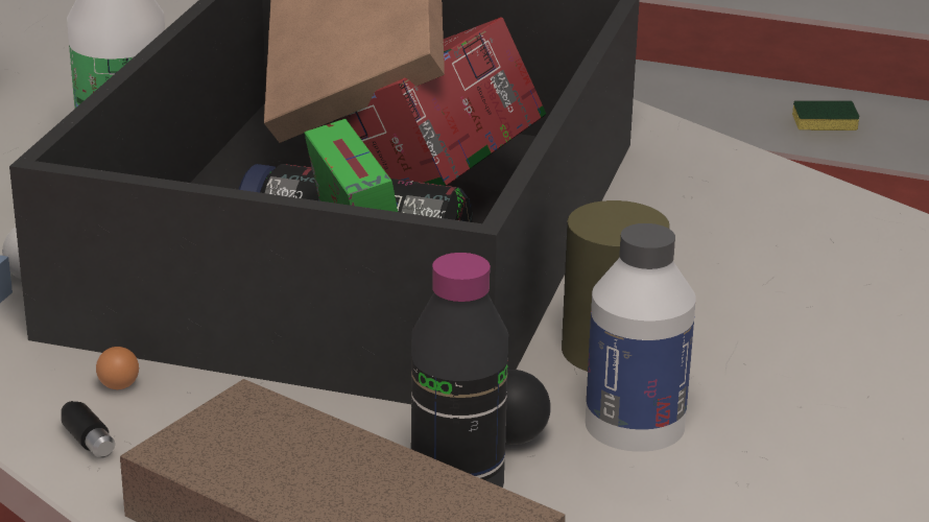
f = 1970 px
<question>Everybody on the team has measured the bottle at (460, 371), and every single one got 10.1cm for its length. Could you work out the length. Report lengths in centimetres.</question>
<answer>10.1cm</answer>
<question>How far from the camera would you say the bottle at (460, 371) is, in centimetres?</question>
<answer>Approximately 88.4cm</answer>
